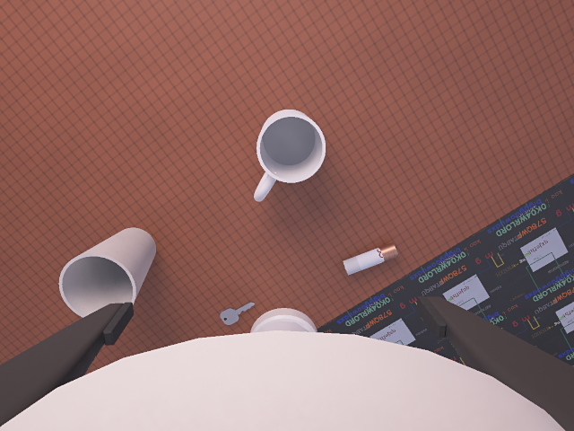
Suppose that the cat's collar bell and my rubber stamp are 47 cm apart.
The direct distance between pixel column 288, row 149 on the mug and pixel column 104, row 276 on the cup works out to 25.2 cm.
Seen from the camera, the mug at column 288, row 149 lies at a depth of 46.4 cm.
